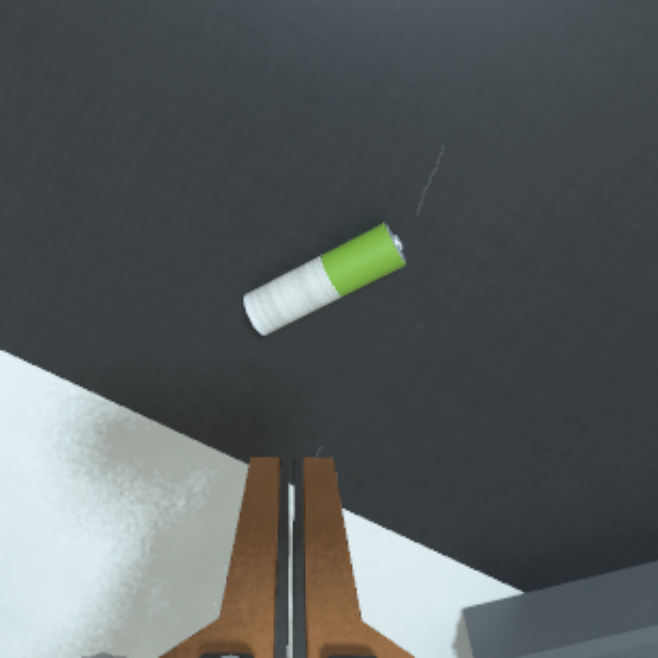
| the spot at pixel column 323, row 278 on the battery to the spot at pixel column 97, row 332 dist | 3.2 inches |
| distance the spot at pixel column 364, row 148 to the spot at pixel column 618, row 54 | 3 inches |
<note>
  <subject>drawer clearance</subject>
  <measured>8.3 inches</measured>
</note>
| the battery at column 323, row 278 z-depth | 8.1 inches |
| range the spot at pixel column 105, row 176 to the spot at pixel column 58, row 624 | 7.4 inches |
